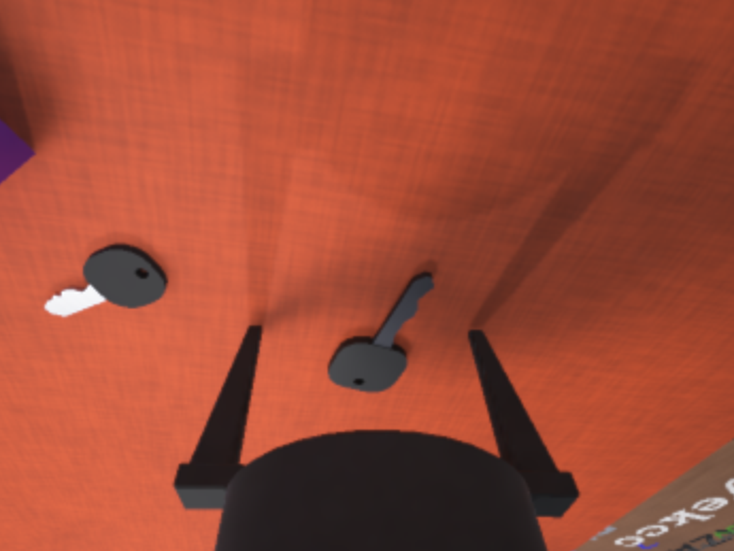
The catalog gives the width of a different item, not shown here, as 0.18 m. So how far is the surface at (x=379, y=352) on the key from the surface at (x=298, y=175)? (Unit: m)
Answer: The distance from the surface at (x=379, y=352) on the key to the surface at (x=298, y=175) is 0.069 m.
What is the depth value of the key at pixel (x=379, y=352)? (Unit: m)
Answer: Relative to the camera, the key at pixel (x=379, y=352) sits at a depth of 0.15 m.
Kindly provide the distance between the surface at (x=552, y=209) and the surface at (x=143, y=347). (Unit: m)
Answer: Going straight from the surface at (x=552, y=209) to the surface at (x=143, y=347) covers 0.136 m.
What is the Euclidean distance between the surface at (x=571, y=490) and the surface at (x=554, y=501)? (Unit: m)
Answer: Measured point to point, the surface at (x=571, y=490) and the surface at (x=554, y=501) are 0.005 m apart.
